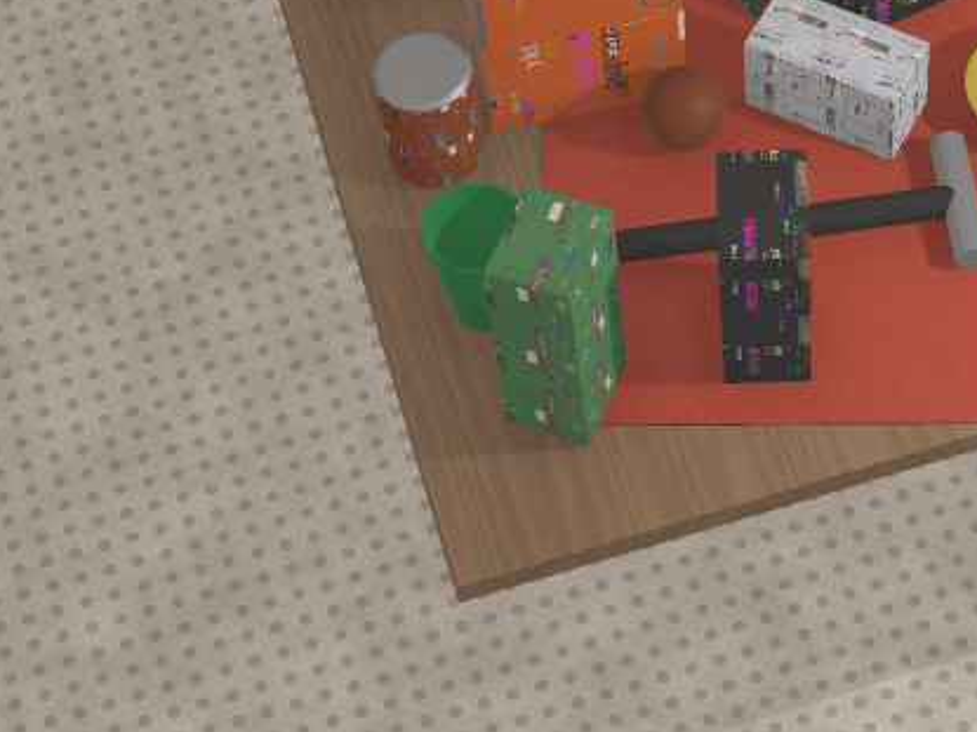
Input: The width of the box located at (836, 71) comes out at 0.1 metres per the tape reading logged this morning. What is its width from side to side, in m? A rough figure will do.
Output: 0.1 metres
